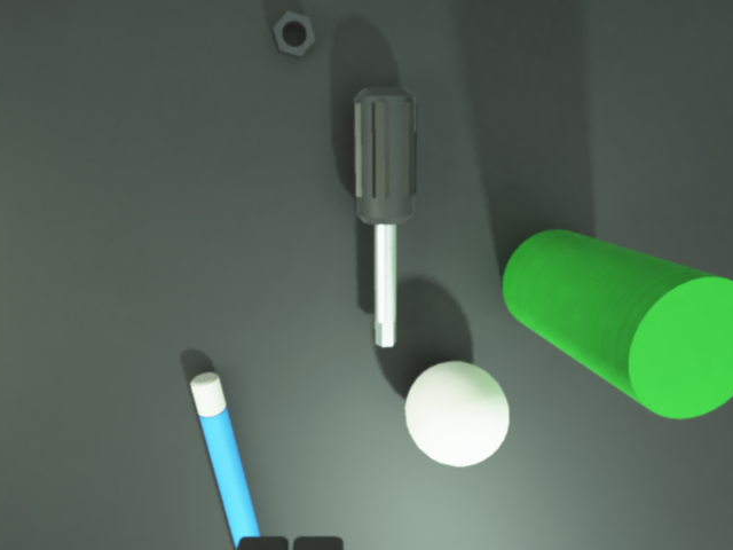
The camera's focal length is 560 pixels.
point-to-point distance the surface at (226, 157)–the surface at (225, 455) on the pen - 114 mm
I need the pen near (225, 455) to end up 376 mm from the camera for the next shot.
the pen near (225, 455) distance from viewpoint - 217 mm
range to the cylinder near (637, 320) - 161 mm
